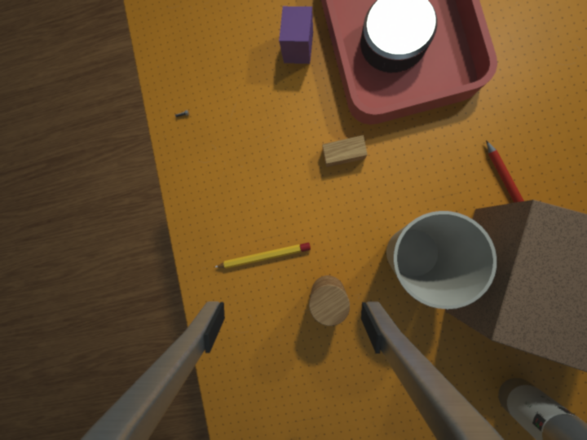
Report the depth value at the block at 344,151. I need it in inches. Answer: 13 inches
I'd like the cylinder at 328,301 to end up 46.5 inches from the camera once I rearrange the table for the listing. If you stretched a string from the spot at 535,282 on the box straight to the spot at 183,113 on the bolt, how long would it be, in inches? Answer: 17.4 inches
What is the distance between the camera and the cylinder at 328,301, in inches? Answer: 11 inches
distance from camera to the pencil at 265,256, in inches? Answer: 13.5 inches
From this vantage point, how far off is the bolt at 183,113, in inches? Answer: 14.6 inches
